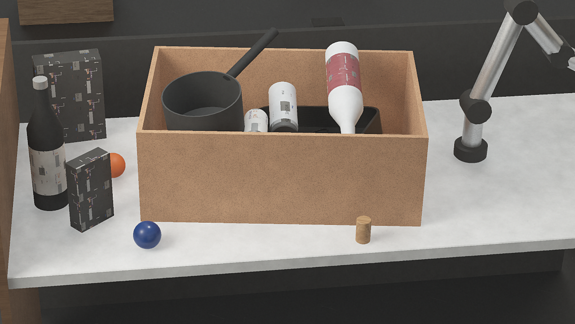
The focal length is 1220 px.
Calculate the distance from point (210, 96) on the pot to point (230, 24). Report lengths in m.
2.42
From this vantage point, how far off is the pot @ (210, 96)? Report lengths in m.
2.68
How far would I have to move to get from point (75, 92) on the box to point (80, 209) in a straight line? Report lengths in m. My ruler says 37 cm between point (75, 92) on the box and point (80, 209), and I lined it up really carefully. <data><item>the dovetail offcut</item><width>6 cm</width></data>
0.37
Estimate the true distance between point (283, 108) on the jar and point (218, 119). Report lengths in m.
0.22
